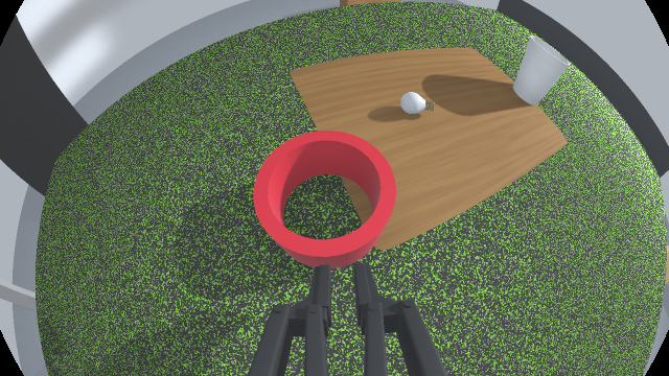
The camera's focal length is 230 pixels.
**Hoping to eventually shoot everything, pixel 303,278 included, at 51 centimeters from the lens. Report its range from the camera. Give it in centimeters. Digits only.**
16

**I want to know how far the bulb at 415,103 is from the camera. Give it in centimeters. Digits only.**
23

